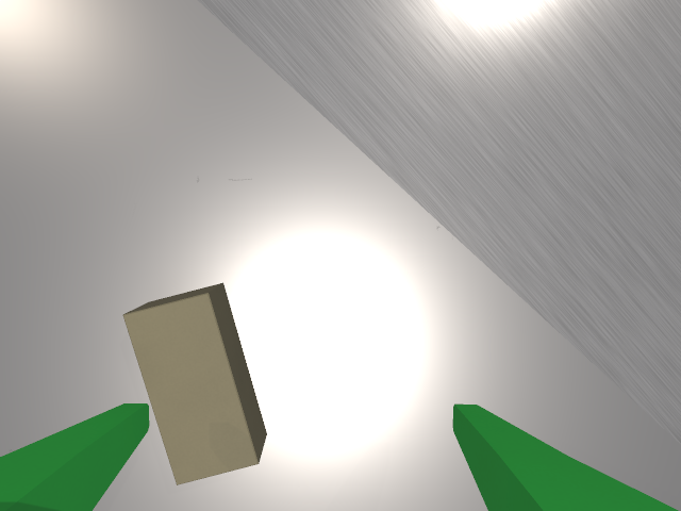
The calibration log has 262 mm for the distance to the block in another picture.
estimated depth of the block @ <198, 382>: 152 mm
